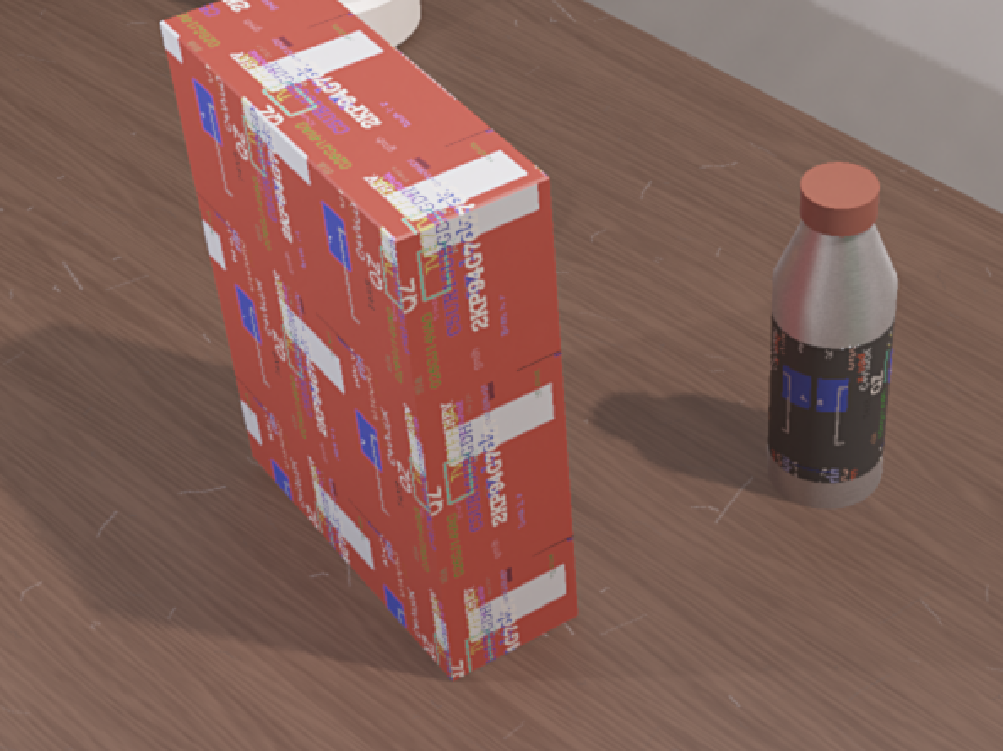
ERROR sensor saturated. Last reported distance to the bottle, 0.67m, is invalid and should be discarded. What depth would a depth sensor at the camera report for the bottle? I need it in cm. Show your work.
Real size ≈ 4.9 cm
Endpoints: (770, 330), (893, 340)
Size in pixels = √((893 − 770)² + (340 − 330)²) = 123 px
Focal length ≈ 2090 px
Depth = focal length × real size ÷ size in pixels = 2090 × 4.9 ÷ 123 = 83.3 cm
